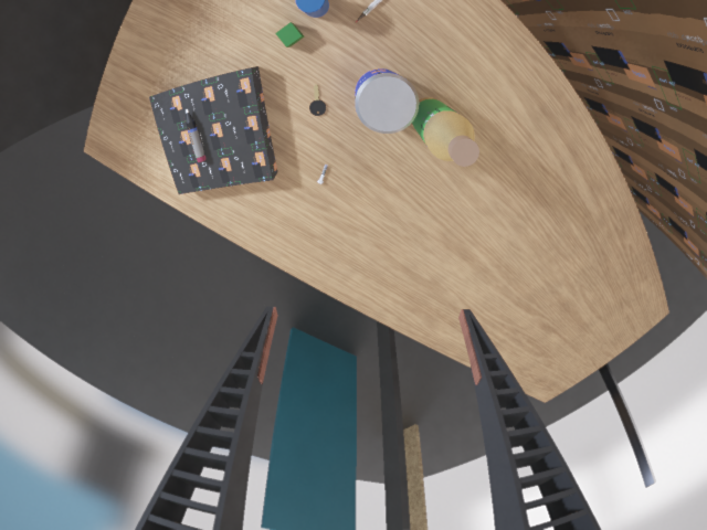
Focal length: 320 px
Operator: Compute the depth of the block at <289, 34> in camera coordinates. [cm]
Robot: 34 cm.
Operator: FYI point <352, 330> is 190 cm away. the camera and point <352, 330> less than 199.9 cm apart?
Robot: Yes.
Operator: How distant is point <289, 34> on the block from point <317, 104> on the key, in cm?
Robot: 10.5 cm.
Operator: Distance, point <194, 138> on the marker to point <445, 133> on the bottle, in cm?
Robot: 32.1 cm.
